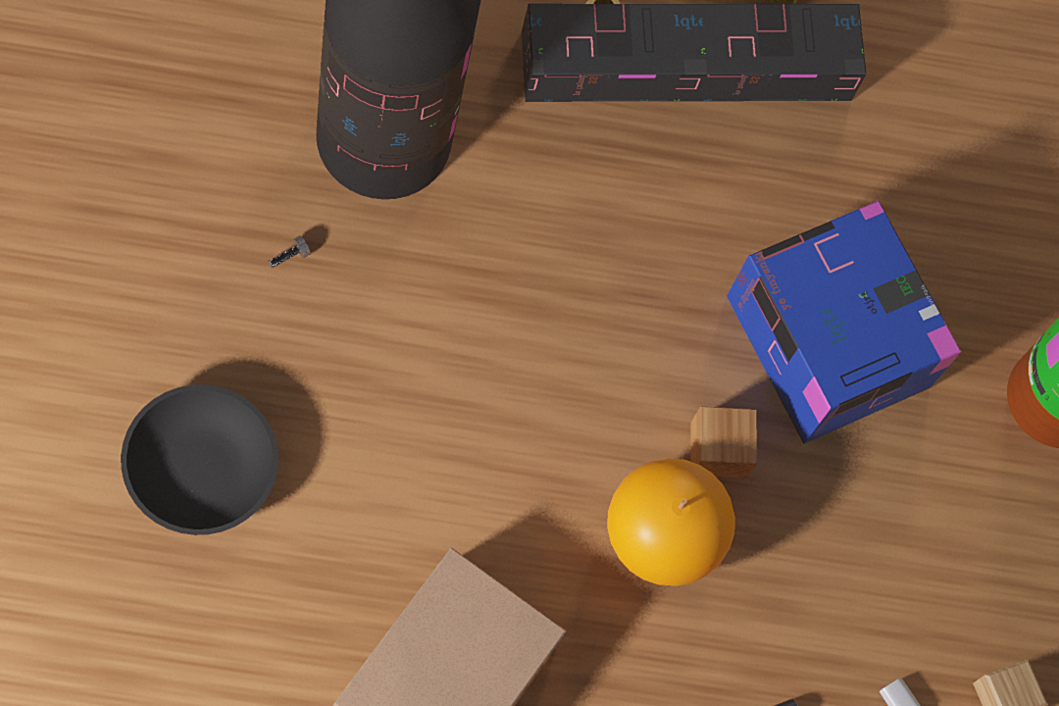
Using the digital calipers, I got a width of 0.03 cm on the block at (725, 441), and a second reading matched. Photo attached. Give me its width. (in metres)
Roughly 0.03 m. The 0.03 cm figure must have the wrong number or unit.
